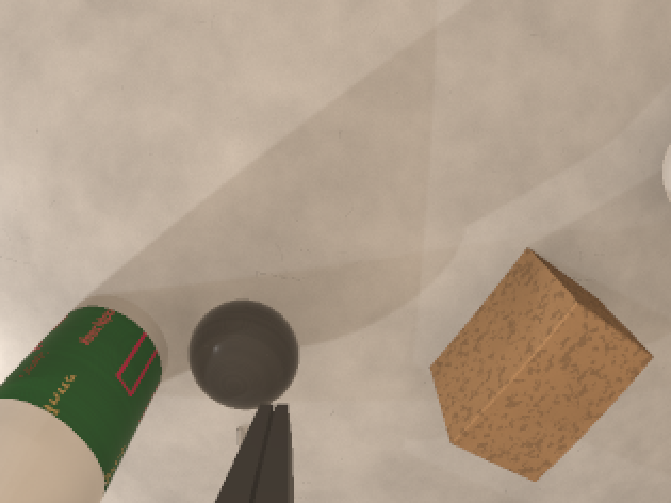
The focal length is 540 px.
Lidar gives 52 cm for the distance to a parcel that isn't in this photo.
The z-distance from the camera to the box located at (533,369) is 22.3 cm.
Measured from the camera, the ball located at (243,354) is 24.1 cm away.
